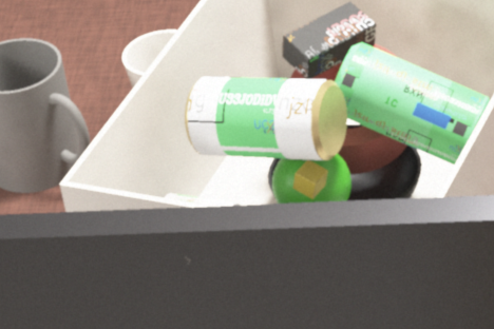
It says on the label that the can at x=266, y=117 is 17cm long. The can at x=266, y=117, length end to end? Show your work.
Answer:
Actual size = 17.0 cm (as stated)
Answer: 17.0 cm
